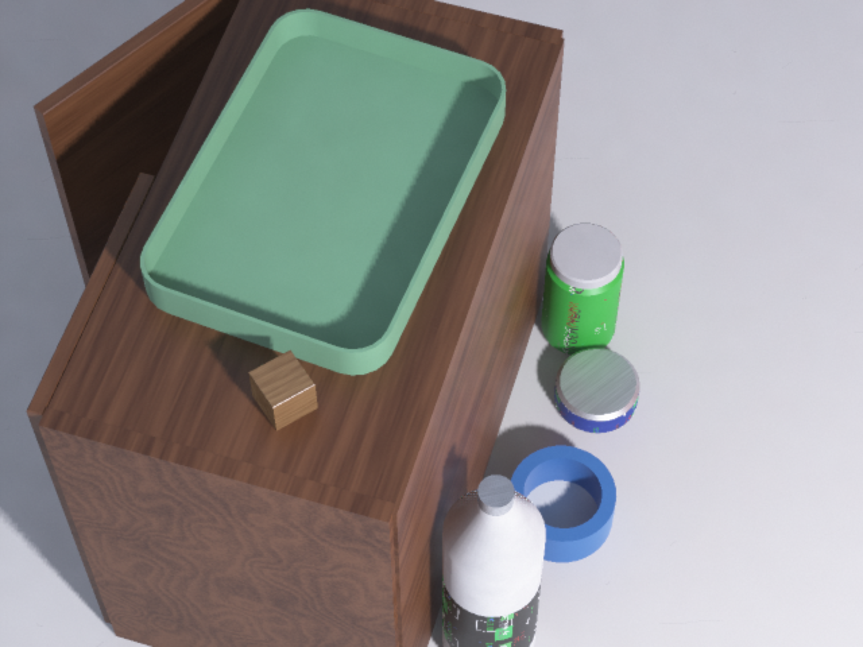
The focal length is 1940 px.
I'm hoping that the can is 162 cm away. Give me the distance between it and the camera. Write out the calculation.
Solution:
Physical span ≈ 8.2 cm
Edges: (556, 386), (638, 395)
Apparent span = √((638 − 556)² + (395 − 386)²) = 82 px
Depth = focal length × physical span ÷ apparent span = 1940 × 8.2 ÷ 82 = 194.0 cm
